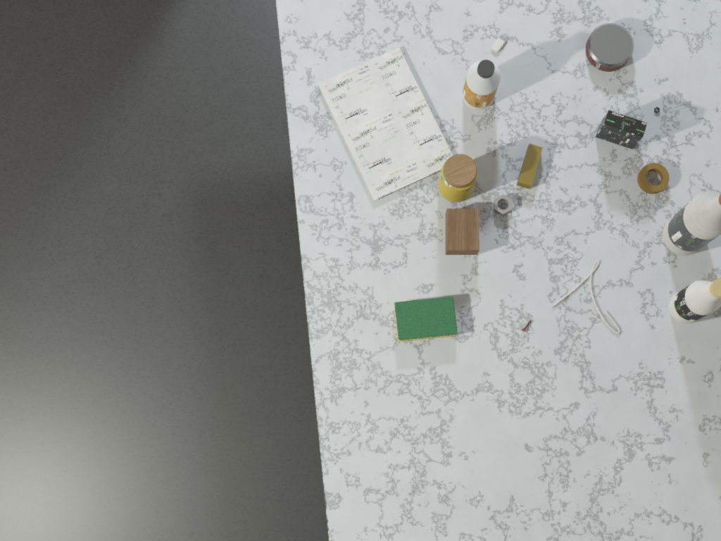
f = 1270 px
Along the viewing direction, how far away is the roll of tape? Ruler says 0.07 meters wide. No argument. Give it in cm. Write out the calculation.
Actual size = 7.0 cm, as given
Opposite edges: (642, 189), (664, 167)
Apparent size = sqrt((664 - 642)**2 + (189 - 167)**2) = 31 px
Distance = focal length * actual size / apparent size = 1270 * 7.0 / 31 = 286.8 cm
